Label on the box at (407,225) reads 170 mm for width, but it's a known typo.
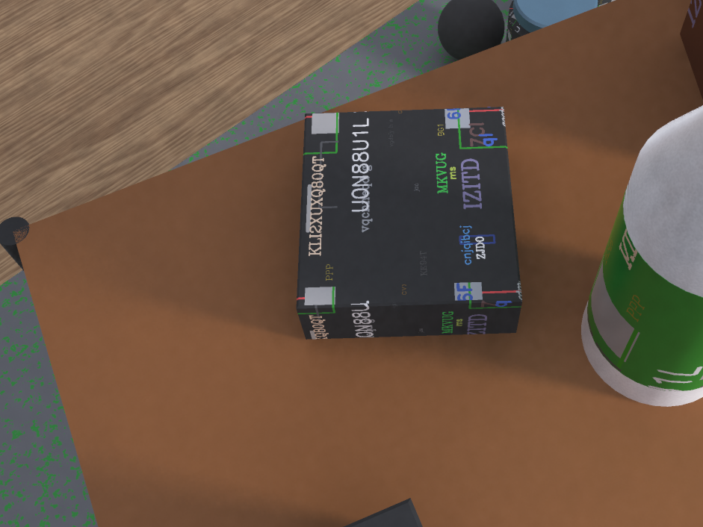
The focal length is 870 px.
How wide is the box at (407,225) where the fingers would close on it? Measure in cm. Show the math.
Distance from the camera ≈ 30.9 cm
Edges: (299, 226), (514, 219)
Apparent size = √((514 − 299)² + (226 − 219)²) = 215 px
True size = distance from the camera × apparent size / focal length = 30.9 × 215 / 870 = 7.6 cm
